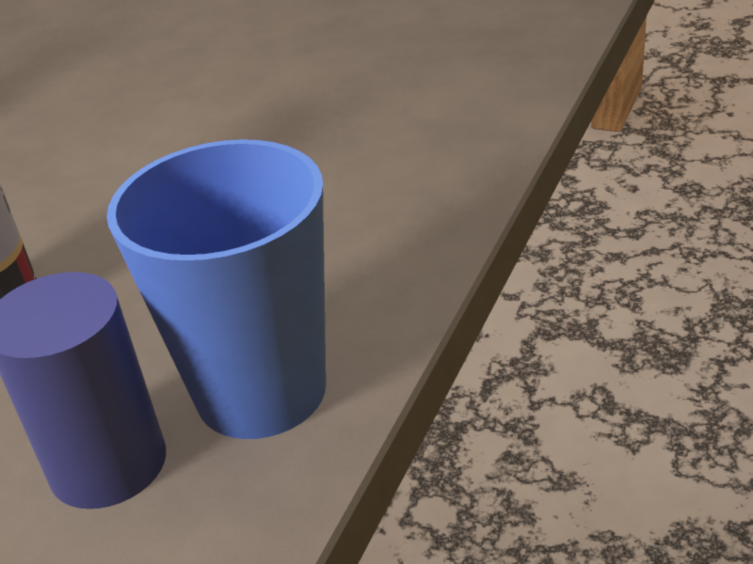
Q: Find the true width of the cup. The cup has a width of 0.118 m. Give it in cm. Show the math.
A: Physical size ≈ 11.8 cm (given)
Answer: 11.8 cm
